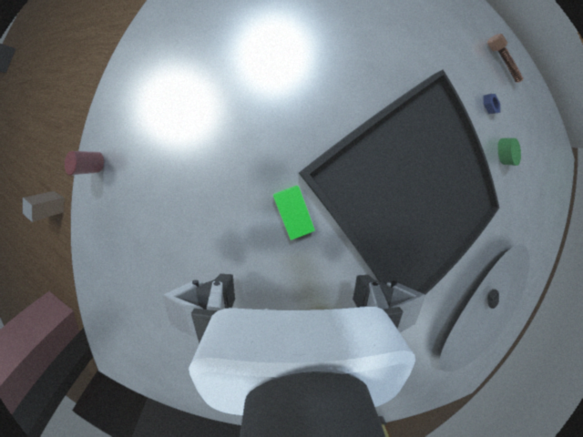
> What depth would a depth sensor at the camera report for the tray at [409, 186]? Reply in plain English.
About 17.3 centimetres.
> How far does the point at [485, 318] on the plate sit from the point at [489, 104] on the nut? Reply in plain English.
Just about 35.3 centimetres.
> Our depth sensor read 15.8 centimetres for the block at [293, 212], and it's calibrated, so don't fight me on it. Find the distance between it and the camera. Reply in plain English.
The camera is 15.8 centimetres from the block at [293, 212].
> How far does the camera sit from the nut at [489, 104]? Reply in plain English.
15.3 centimetres.
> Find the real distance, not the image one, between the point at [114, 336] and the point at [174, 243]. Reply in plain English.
I get 19.7 centimetres.
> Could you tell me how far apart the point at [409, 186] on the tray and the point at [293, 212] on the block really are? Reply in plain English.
Straight line: 11 centimetres.
